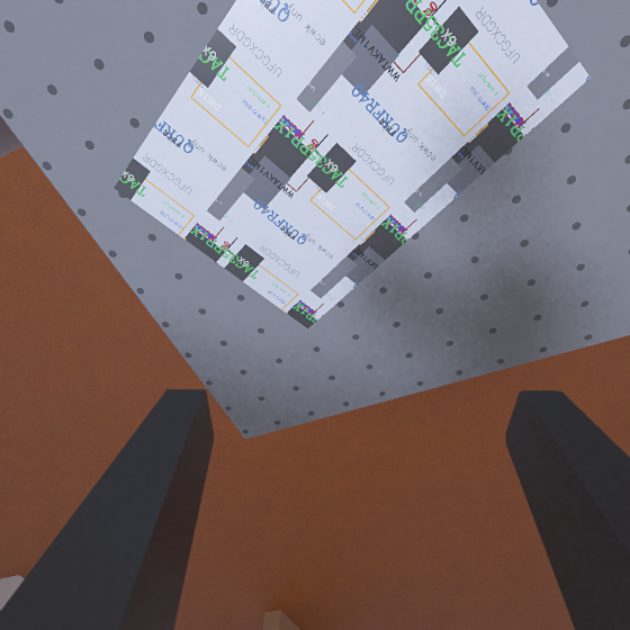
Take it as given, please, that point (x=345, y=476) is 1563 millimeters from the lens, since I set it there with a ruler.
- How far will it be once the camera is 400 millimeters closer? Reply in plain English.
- It works out to 1163 millimeters.
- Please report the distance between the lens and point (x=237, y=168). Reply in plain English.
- The depth is 361 millimeters.
